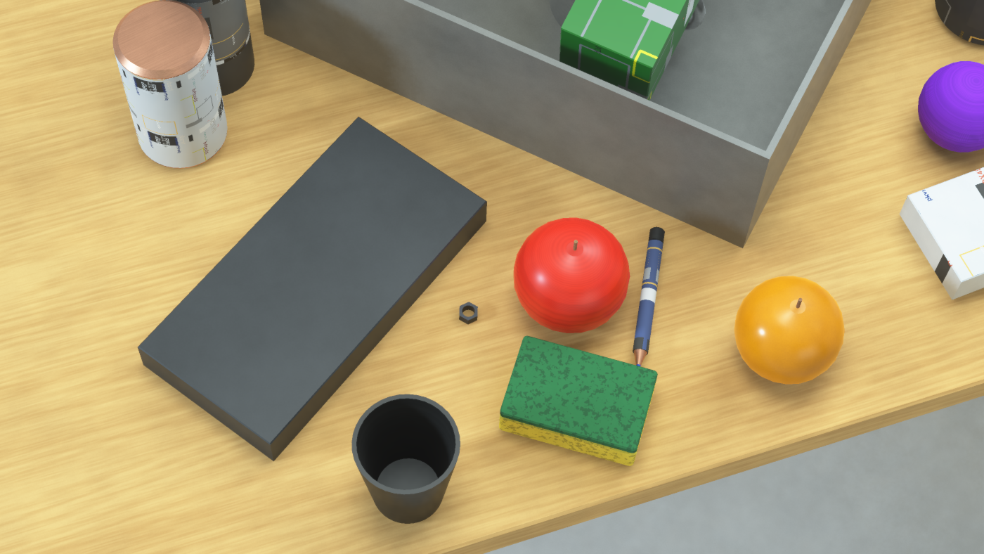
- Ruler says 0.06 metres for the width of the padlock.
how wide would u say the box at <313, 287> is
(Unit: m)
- 0.12 metres
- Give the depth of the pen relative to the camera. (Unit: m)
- 1.27 metres
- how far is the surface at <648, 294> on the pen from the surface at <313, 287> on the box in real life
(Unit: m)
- 0.23 metres
